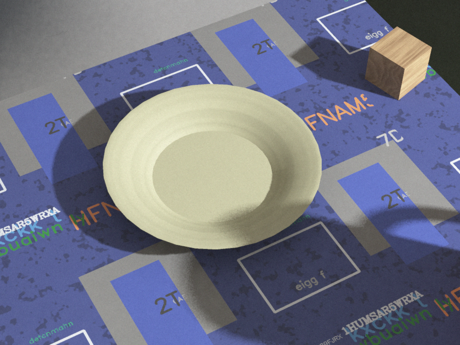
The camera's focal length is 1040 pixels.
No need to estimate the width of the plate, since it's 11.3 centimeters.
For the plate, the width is 11.3 centimeters.
